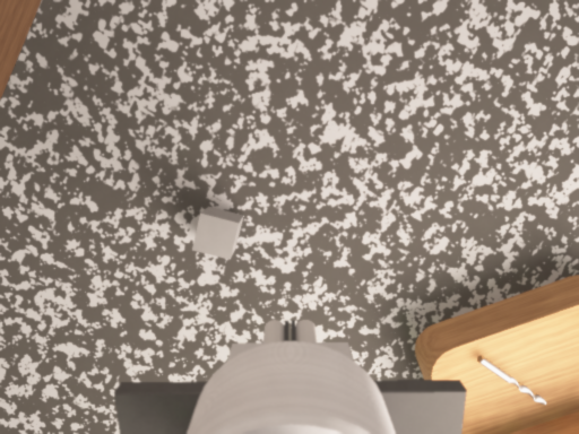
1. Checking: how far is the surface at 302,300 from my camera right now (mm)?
249
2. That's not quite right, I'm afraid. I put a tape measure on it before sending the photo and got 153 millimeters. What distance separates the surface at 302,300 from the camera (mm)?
153
